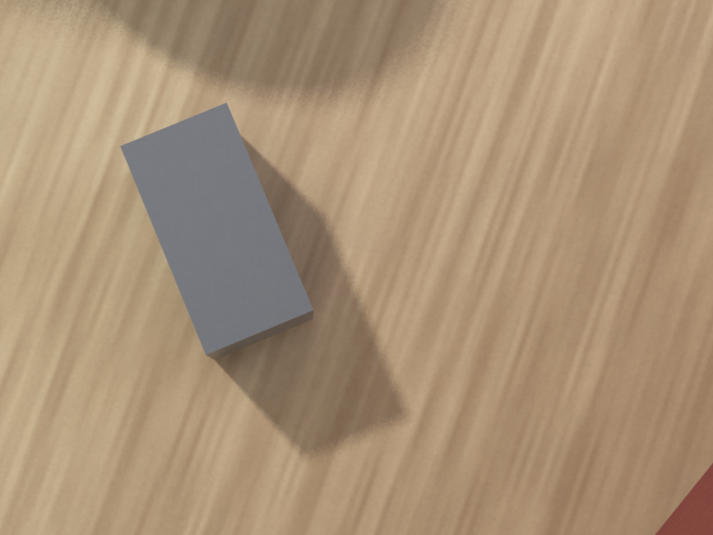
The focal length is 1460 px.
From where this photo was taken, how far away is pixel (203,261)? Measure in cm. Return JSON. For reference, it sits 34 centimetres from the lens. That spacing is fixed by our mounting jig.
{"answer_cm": 34}
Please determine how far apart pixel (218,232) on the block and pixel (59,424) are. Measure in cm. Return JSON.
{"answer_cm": 6.9}
